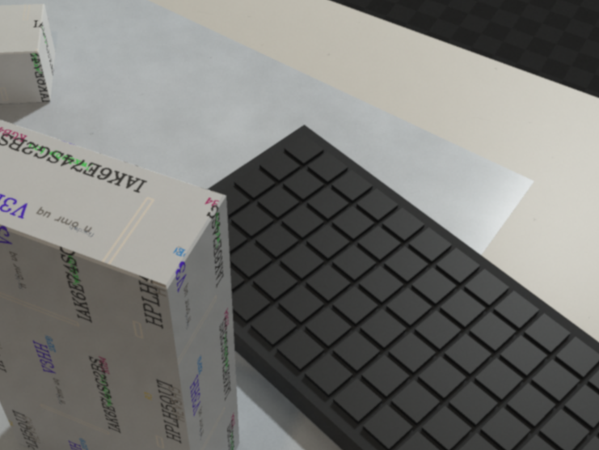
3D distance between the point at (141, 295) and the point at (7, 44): 32 cm
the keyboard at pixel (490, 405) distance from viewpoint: 43.9 cm
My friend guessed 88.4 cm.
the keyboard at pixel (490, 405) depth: 43.9 cm
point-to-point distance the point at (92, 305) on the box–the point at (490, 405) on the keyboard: 21 cm
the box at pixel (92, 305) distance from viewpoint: 31.1 cm
